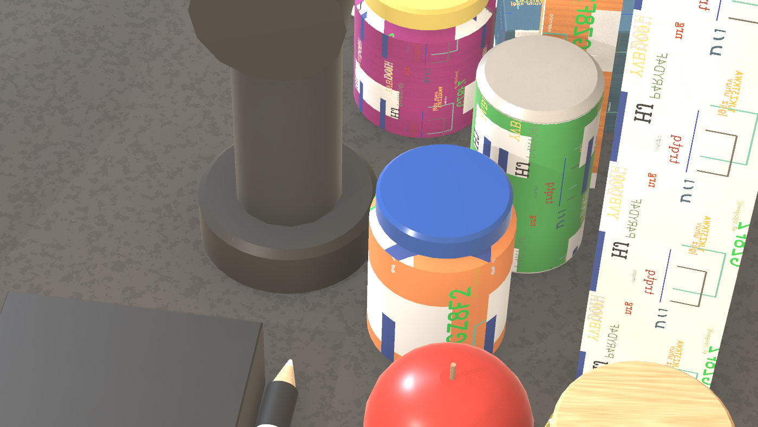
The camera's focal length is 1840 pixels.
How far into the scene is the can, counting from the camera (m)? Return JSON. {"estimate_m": 0.931}
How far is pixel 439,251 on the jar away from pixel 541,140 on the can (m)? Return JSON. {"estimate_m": 0.088}
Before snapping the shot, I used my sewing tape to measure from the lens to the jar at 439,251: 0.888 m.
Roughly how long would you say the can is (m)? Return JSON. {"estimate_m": 0.133}
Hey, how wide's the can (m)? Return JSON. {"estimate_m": 0.064}
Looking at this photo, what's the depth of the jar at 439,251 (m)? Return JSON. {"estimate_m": 0.888}
